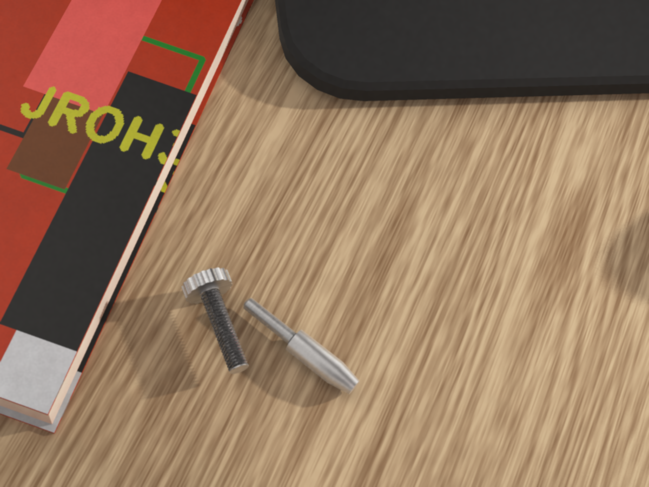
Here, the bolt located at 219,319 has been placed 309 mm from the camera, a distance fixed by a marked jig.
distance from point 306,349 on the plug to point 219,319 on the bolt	26 mm
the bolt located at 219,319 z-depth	309 mm
